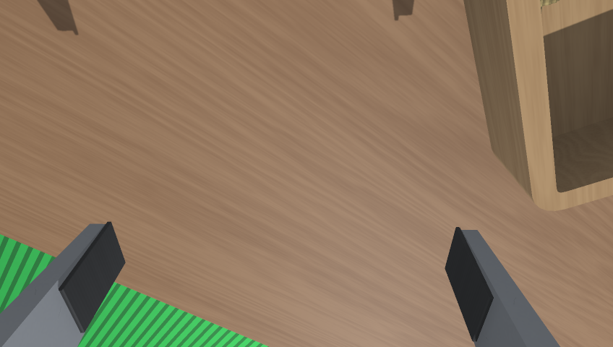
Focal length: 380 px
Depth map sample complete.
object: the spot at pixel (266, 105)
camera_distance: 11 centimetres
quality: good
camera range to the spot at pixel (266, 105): 11 centimetres.
